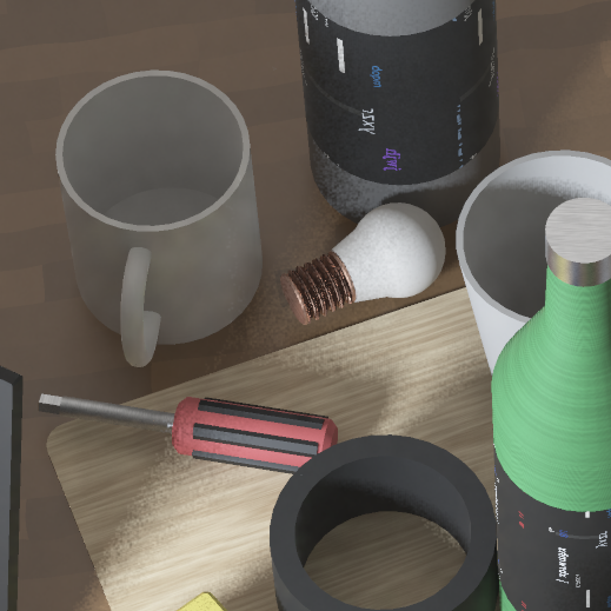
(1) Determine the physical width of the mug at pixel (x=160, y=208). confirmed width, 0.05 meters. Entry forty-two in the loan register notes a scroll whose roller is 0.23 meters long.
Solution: 0.05 meters
